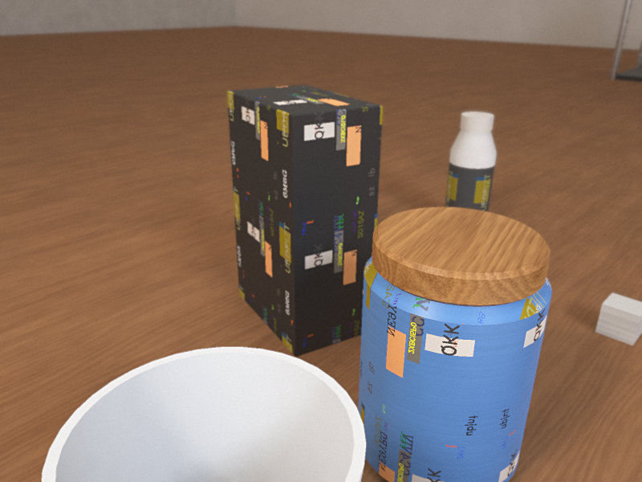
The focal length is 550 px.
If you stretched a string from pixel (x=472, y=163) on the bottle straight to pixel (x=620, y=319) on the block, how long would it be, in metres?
Around 0.203 metres, point to point.
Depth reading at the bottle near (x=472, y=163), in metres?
It's roughly 0.524 metres from the lens.
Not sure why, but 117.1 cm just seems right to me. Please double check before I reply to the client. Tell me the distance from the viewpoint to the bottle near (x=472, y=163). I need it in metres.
Its depth is about 0.524 metres.
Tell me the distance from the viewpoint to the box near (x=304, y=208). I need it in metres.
Around 0.324 metres.
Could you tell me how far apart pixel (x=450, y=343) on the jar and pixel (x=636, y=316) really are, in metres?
Just about 0.22 metres.
